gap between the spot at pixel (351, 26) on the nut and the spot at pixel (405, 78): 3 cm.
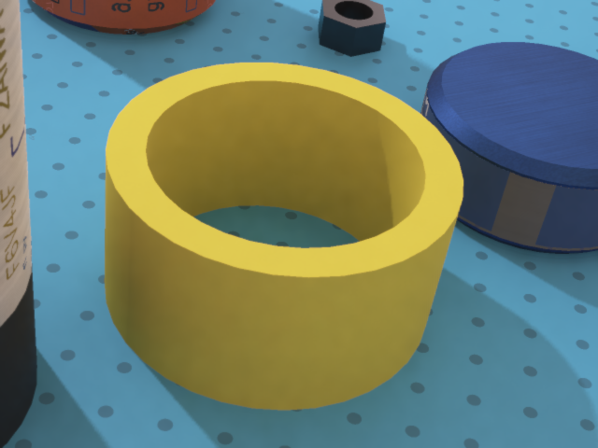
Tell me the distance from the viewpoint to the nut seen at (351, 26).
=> 41.3 cm
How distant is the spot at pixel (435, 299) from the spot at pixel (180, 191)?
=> 8.5 cm
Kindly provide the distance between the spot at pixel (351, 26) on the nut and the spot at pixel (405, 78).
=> 3 cm
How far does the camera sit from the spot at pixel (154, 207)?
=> 25.5 cm
